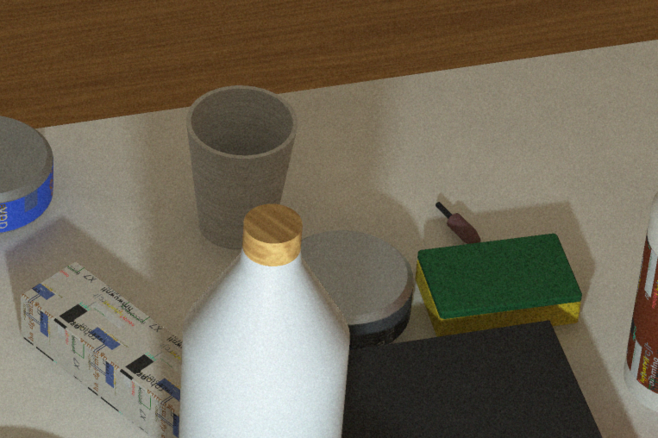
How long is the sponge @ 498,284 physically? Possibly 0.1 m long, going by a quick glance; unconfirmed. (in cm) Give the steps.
Depth: about 211.2 cm
Edge pixels: (421, 296), (574, 277)
Span in the image = sqrt((574 - 421)^2 + (296 - 277)^2) = 154 px
Focal length: about 3380 px
Physical span = depth * span in the image / focal length = 211.2 * 154 / 3380 = 9.6 cm
